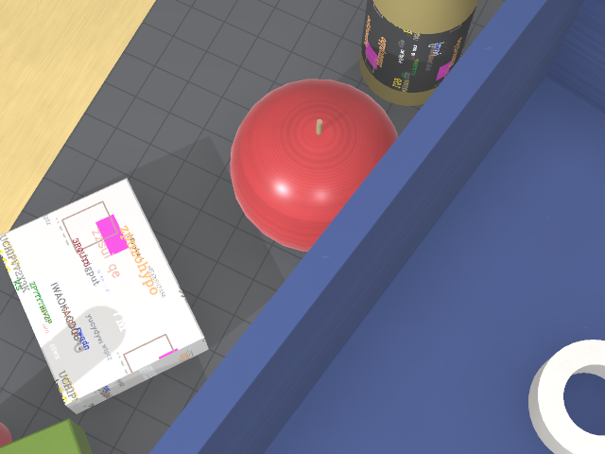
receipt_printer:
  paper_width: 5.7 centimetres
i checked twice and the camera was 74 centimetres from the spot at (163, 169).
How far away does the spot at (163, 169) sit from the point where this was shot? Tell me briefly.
No need to estimate: it's 74 centimetres.
